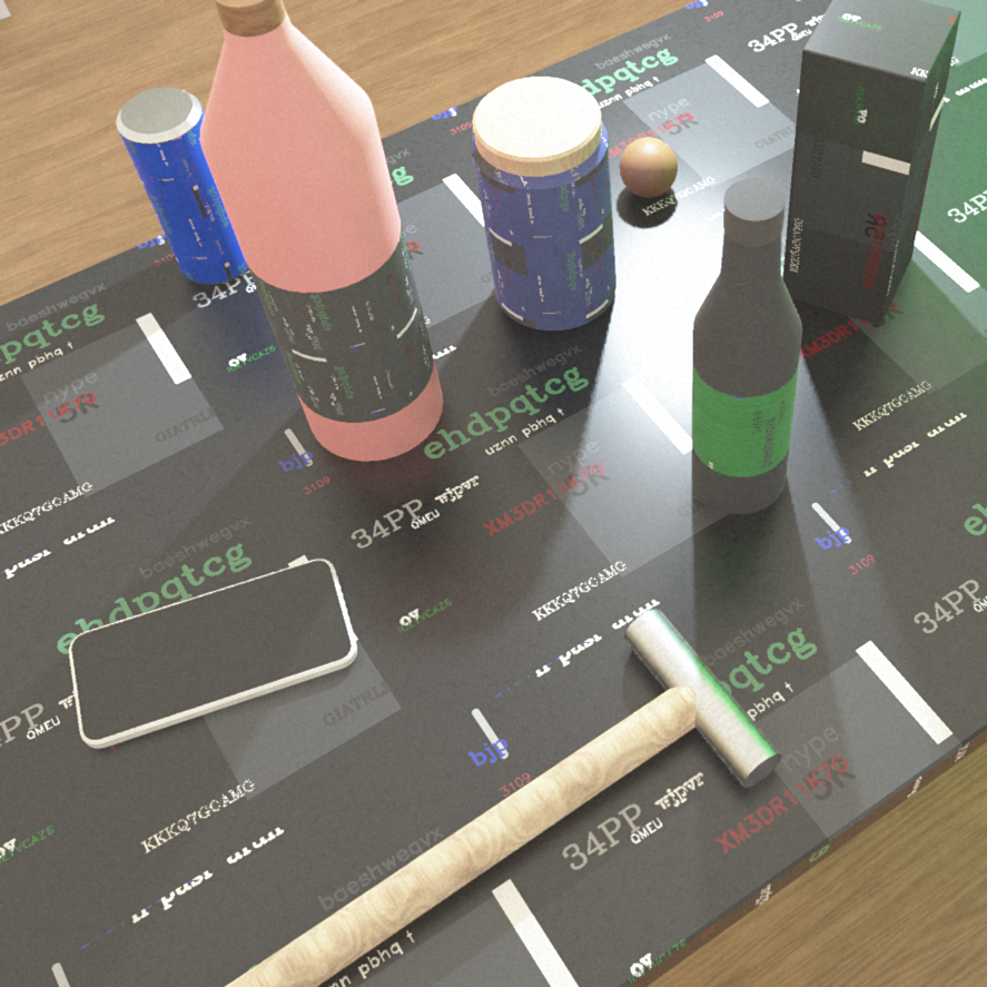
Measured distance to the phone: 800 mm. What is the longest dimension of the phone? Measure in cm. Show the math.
Depth = 80.0 cm (from the question)
Edges: (75, 695), (347, 610)
Size in pixels = √((347 − 75)² + (695 − 610)²) = 285 px
Focal length ≈ 1300 px
Actual size = depth × size in pixels ÷ focal length = 80.0 × 285 ÷ 1300 = 17.5 cm
